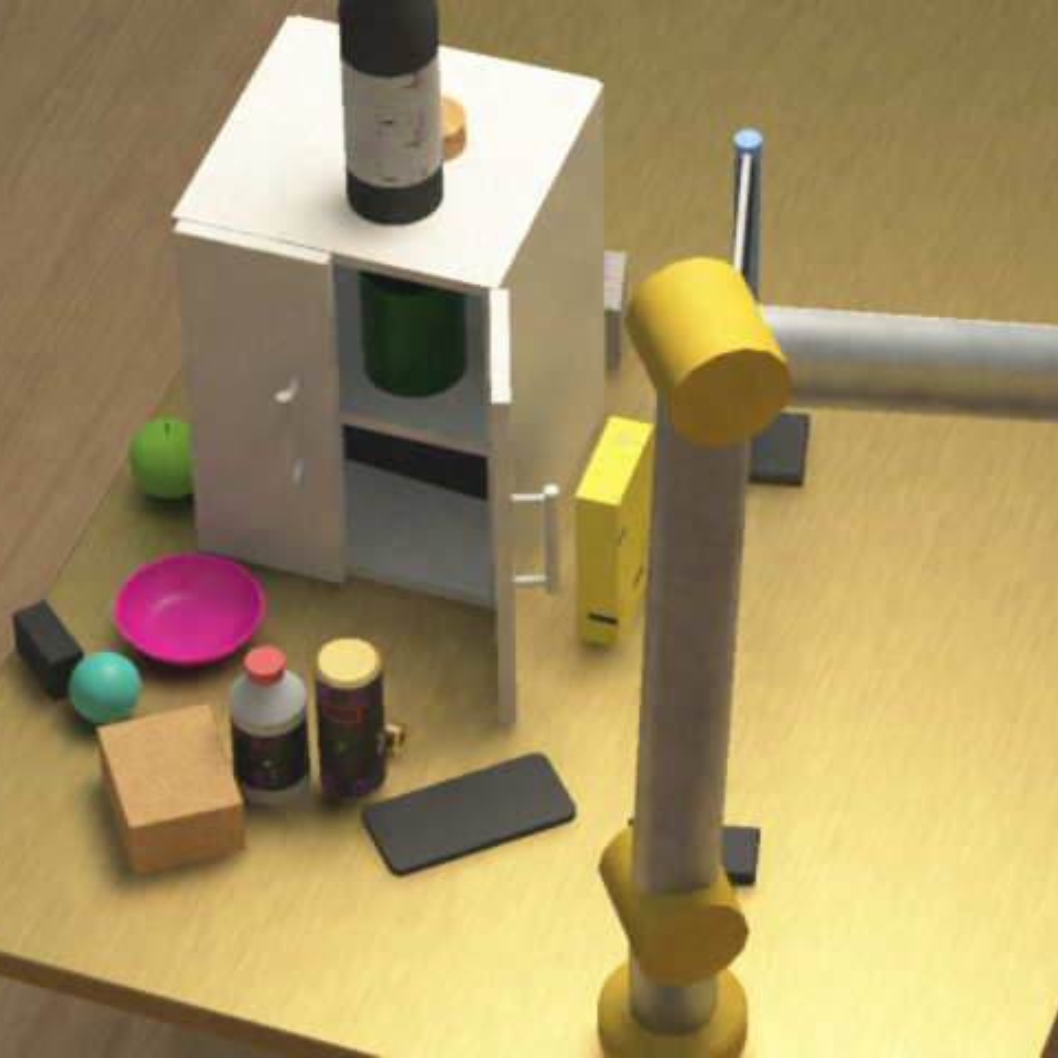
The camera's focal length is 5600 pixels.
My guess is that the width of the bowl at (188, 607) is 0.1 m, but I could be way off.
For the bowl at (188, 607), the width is 0.12 m.
